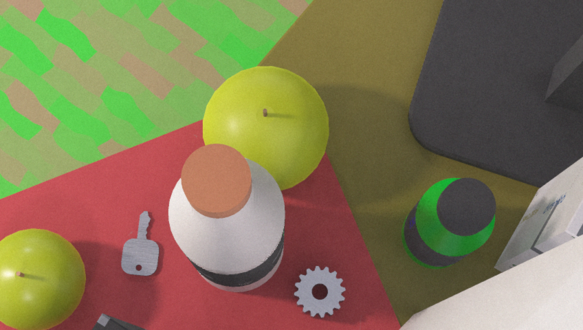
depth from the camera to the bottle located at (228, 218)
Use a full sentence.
The distance from the camera to the bottle located at (228, 218) is 18.3 inches.
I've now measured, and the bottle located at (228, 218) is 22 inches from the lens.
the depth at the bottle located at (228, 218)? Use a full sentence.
In camera coordinates, the bottle located at (228, 218) has a depth of 22 inches.
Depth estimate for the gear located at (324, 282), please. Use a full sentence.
In camera coordinates, the gear located at (324, 282) has a depth of 30.7 inches.
